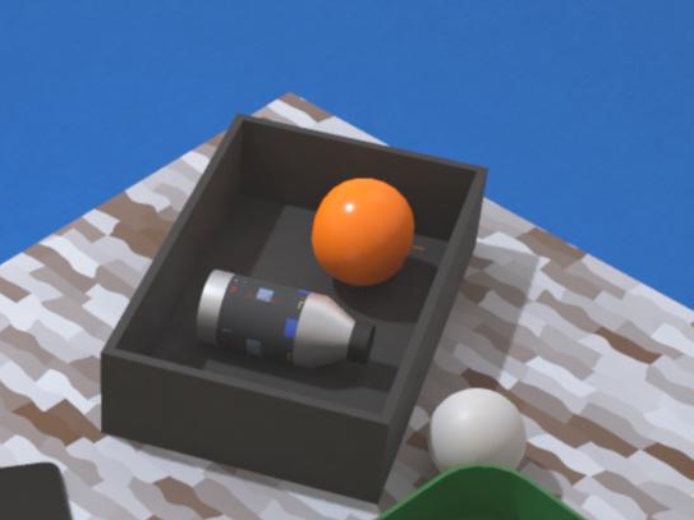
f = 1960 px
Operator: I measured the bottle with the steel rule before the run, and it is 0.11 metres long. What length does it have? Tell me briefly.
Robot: The longest visible dimension of the bottle is 0.11 metres.
